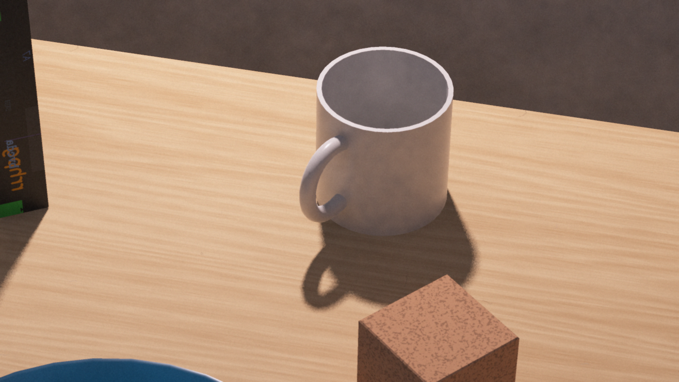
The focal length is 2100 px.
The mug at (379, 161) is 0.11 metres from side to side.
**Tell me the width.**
0.11 metres

